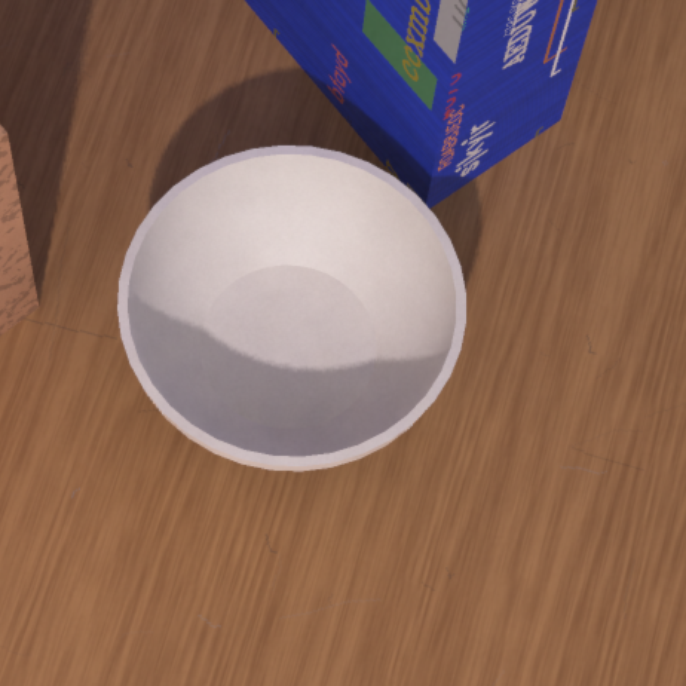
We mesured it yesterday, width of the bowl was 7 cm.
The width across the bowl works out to 7 cm.
